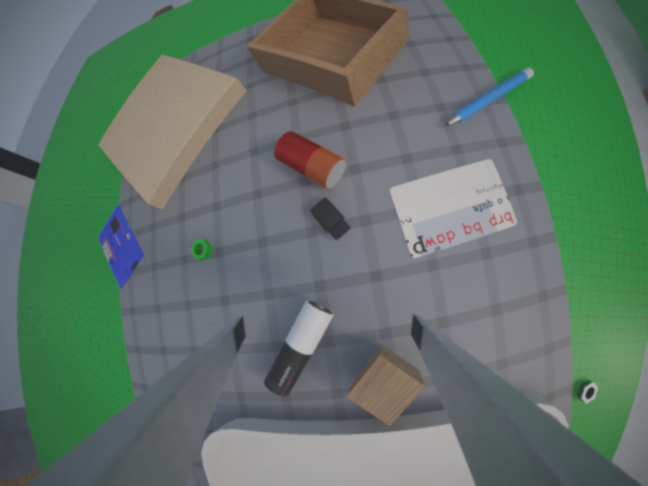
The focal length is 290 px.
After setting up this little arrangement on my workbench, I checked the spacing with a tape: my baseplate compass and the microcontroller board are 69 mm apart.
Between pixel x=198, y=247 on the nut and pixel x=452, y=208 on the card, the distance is 206 mm.
